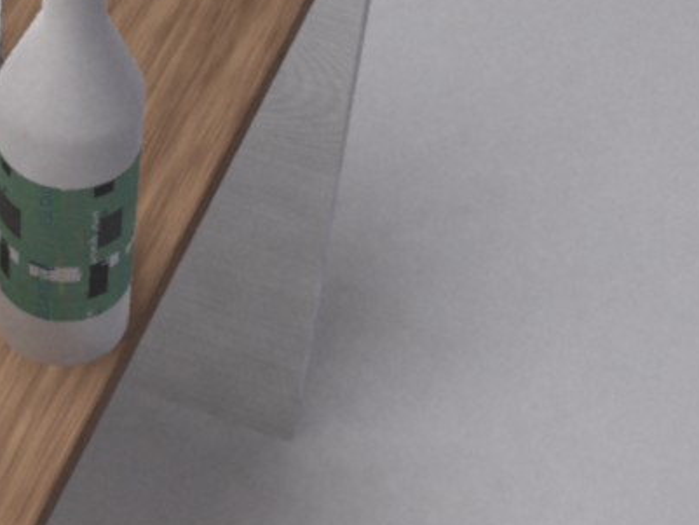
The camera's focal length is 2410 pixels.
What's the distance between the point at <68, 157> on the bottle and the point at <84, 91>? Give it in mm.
39 mm
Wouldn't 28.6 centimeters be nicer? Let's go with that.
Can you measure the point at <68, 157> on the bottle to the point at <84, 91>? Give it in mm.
39 mm
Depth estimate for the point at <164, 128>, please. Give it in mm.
1462 mm
